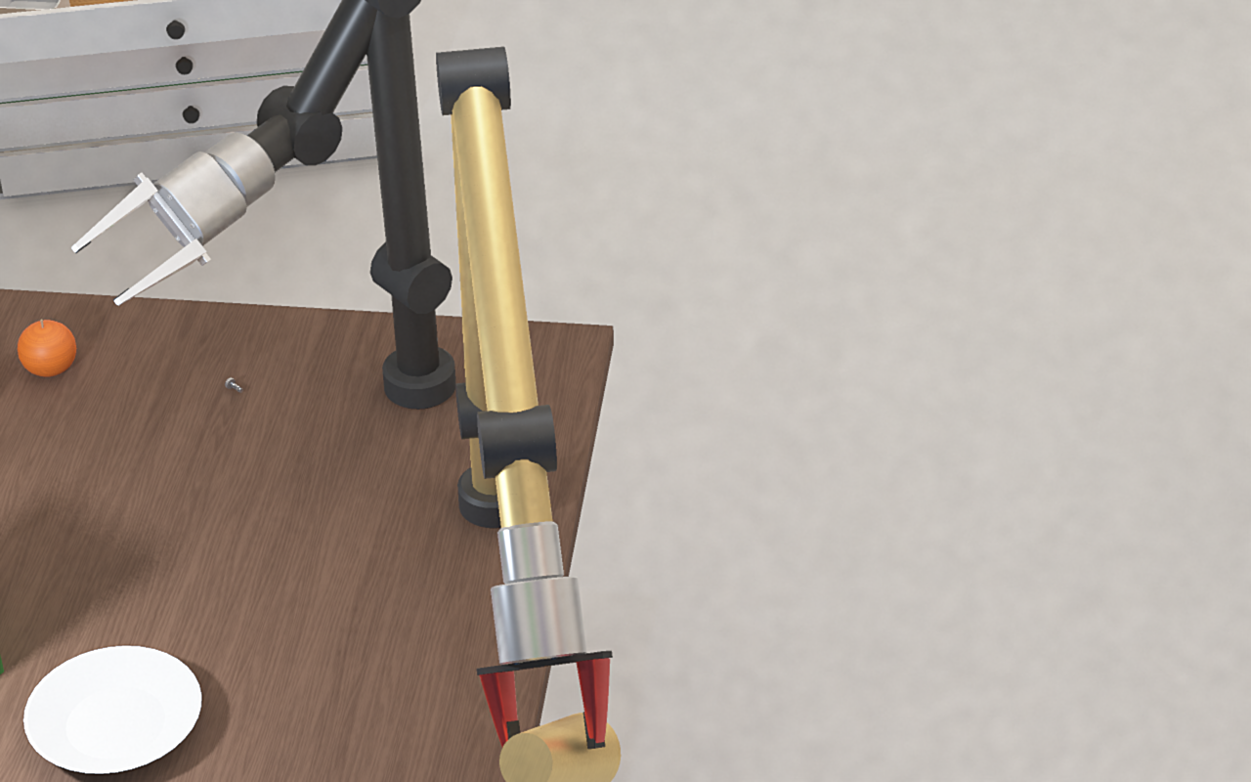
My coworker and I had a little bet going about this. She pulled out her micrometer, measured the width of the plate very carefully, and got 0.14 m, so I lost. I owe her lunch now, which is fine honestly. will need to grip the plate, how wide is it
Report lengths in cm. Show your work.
Physical size = 14.0 cm (your figure)
So the width is 14.0 cm.
